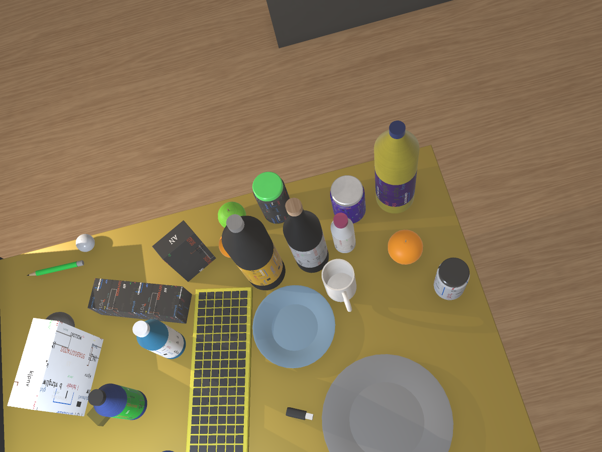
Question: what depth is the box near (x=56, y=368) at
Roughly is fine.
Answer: ~46 in

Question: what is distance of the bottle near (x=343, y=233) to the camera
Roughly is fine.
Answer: ~49 in

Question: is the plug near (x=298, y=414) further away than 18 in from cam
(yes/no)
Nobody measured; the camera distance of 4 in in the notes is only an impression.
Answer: yes

